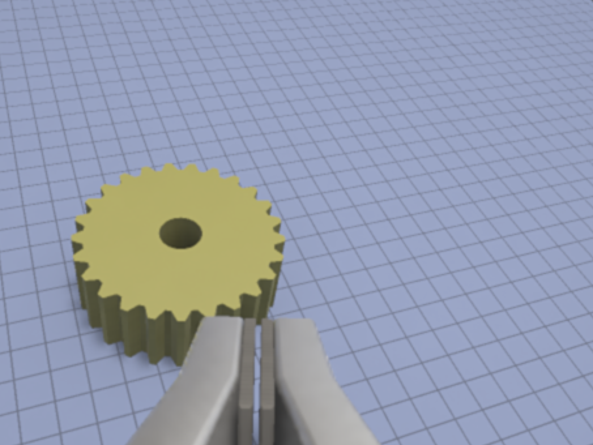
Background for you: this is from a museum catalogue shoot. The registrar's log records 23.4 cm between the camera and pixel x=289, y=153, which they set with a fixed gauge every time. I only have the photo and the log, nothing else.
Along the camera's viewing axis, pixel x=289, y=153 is 23.4 cm out.
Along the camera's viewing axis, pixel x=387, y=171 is 23.5 cm out.
